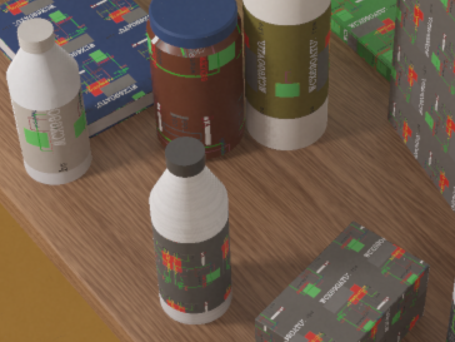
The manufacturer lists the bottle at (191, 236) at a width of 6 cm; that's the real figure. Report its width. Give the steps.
Physical size = 6.0 cm (given)
So the width is 6.0 cm.
